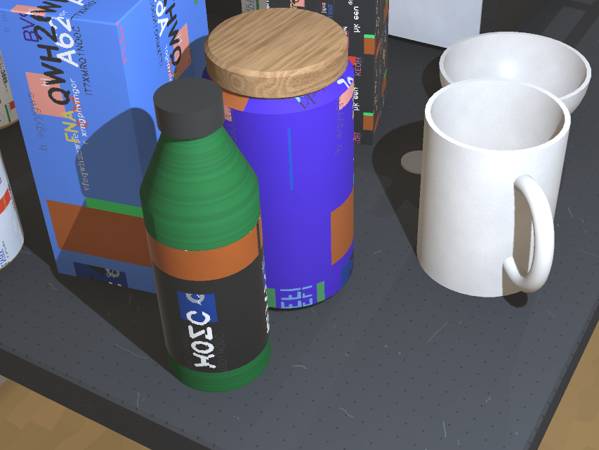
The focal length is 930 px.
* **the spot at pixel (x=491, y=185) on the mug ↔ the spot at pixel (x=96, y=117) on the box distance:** 21 cm
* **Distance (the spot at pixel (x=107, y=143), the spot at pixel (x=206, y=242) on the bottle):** 10 cm
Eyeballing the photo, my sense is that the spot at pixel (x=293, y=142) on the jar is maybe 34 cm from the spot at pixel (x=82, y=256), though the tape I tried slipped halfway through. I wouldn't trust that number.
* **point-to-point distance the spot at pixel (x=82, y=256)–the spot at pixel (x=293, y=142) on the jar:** 16 cm
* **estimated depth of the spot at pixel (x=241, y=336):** 46 cm
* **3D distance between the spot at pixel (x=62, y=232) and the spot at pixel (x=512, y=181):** 25 cm
